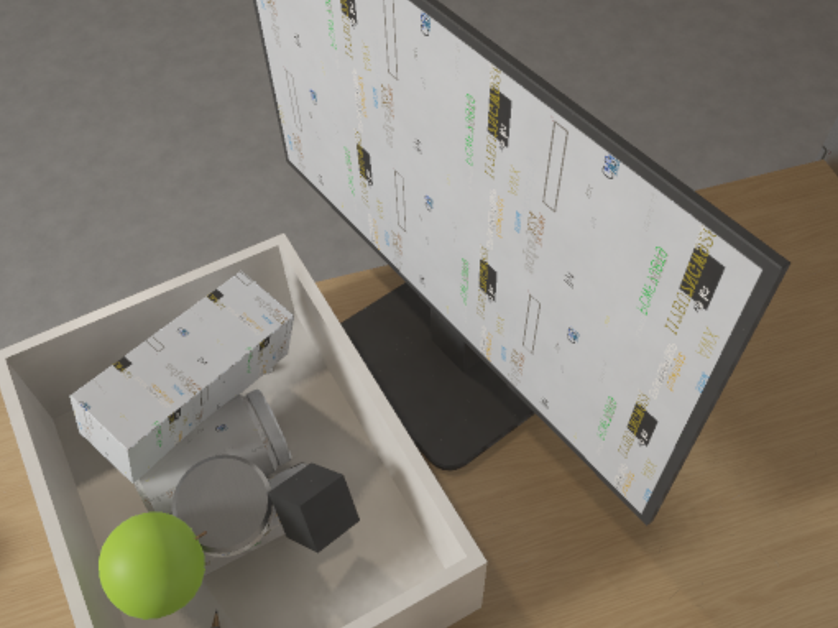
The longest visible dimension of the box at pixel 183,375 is 8 inches.
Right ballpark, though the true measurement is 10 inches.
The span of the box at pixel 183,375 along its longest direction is 10 inches.
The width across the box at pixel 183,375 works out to 4.3 inches.
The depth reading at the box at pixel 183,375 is 36.4 inches.
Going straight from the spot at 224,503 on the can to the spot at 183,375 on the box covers 5.8 inches.
